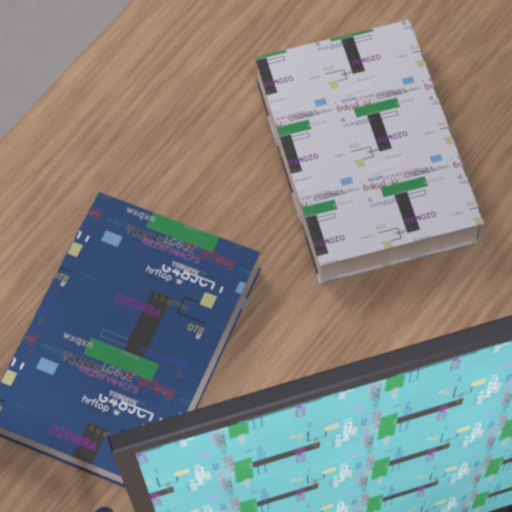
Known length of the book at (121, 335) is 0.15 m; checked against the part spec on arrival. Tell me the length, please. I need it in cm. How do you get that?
True size ≈ 15.0 cm (your figure)
There's nothing to calculate: the length is 15.0 cm.
